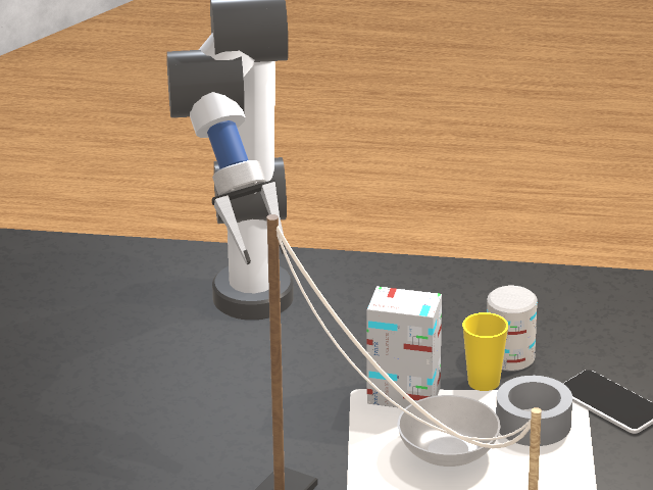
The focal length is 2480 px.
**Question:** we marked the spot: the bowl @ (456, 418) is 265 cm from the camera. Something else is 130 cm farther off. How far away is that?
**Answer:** It works out to 395 cm.

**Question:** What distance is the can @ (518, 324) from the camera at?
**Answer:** 272 cm.

